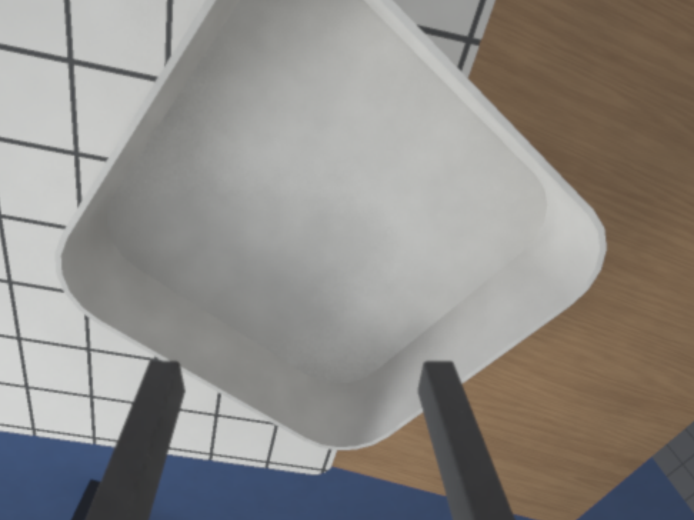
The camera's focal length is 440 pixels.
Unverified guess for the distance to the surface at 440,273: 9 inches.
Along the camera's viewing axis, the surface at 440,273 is 10 inches out.
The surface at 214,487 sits 51 inches from the camera.
